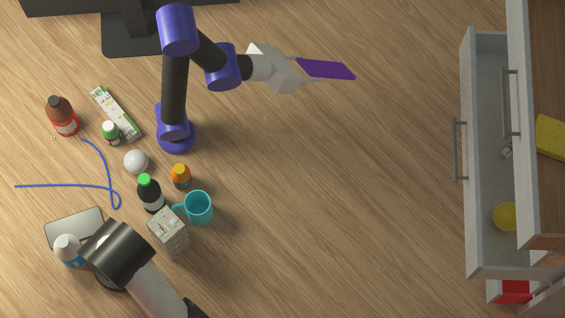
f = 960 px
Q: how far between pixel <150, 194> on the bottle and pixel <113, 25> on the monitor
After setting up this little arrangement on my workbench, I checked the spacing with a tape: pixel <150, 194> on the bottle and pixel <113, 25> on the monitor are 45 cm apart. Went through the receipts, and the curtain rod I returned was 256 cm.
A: As the crow flies, pixel <150, 194> on the bottle to pixel <113, 25> on the monitor is 45 cm.
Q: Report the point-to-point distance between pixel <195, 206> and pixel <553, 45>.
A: A straight line from pixel <195, 206> to pixel <553, 45> would be 80 cm long.
